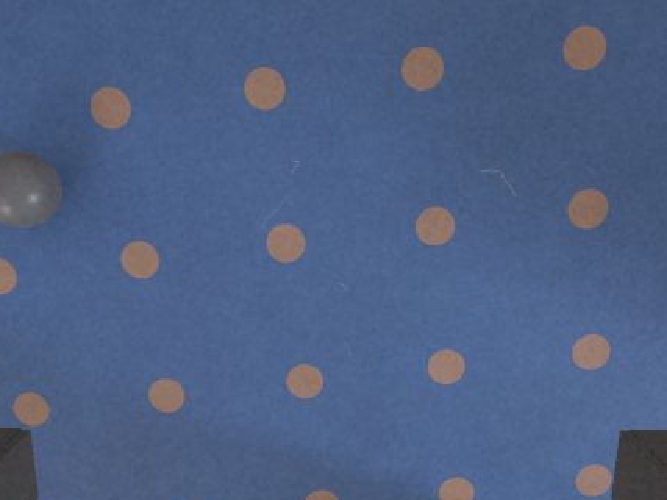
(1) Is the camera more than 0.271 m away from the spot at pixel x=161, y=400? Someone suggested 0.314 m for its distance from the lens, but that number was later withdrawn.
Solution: No.
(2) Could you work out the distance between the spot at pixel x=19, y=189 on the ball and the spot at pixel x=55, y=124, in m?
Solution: 0.033
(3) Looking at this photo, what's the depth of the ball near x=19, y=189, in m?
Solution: 0.195
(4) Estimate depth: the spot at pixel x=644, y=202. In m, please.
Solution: 0.217
